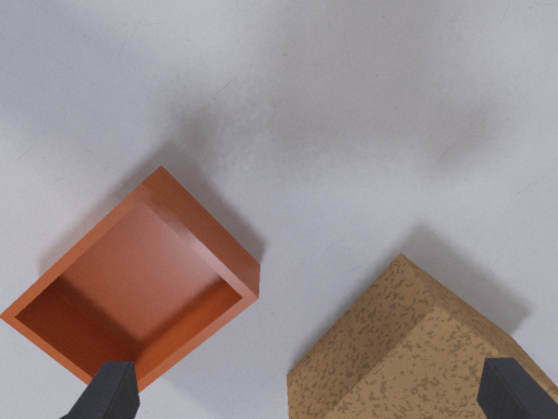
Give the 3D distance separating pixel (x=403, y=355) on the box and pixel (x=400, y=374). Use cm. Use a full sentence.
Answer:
The vector from pixel (x=403, y=355) on the box to pixel (x=400, y=374) has a length of 1.1 cm.
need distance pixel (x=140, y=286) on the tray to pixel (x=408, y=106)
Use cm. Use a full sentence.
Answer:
Measured point to point, pixel (x=140, y=286) on the tray and pixel (x=408, y=106) are 17.6 cm apart.
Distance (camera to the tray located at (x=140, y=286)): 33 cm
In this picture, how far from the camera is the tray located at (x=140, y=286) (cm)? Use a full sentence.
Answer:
The camera sees the tray located at (x=140, y=286) at a depth of 33 cm.
